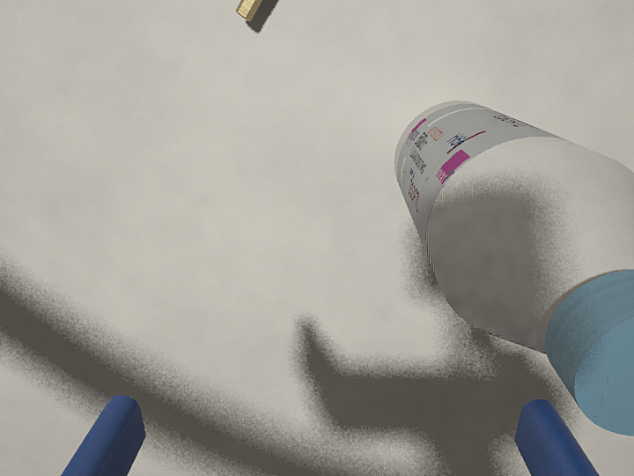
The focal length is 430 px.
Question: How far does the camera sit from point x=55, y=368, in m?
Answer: Somewhere near 0.307 m.

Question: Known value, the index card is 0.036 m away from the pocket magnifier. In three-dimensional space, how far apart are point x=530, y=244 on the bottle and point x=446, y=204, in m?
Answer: Straight line: 0.031 m.

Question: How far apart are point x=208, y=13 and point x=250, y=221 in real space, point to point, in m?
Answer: My estimate is 0.109 m.

